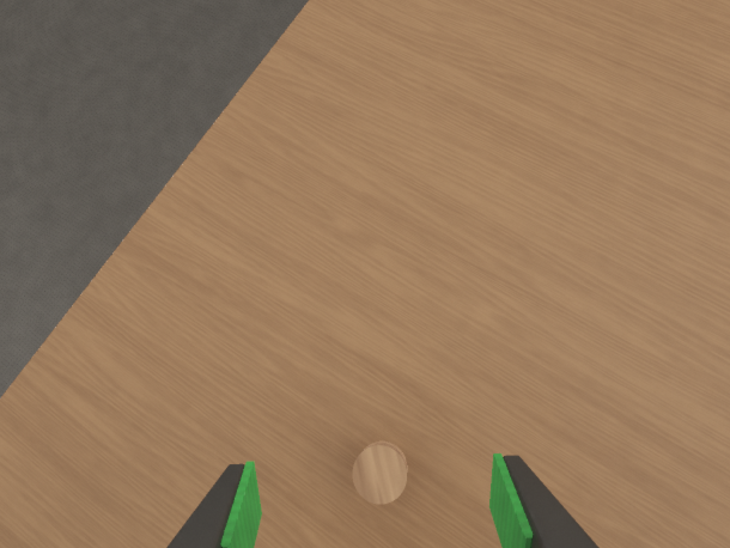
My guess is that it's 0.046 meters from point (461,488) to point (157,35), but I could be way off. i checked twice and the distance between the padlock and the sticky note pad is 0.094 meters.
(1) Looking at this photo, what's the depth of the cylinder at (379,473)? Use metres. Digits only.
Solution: 0.223
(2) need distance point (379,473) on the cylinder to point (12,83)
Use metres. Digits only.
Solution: 1.899
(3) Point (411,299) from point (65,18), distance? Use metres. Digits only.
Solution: 1.9
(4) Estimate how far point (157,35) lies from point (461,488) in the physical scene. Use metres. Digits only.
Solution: 1.732
